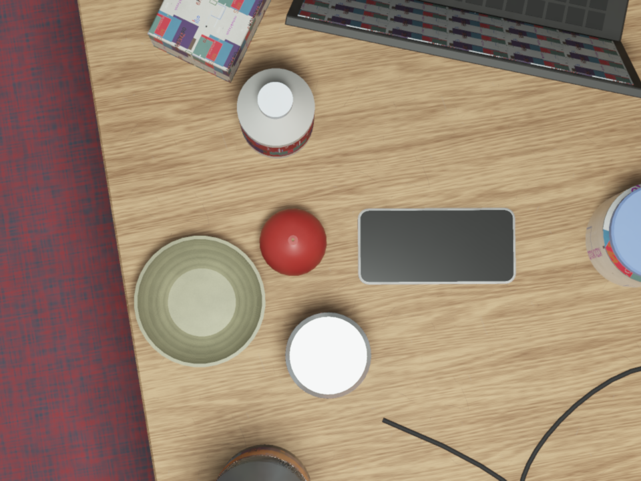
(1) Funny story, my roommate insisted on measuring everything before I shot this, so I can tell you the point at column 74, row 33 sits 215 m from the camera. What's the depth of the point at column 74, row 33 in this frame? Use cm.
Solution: 215 m can't be right. It looks like about 215 cm.
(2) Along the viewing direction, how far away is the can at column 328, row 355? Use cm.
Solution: 138 cm.
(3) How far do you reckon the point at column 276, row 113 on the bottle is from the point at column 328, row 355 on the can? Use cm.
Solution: That's roughly 21 cm.
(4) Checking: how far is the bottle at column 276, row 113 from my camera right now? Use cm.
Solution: It's 137 cm away.
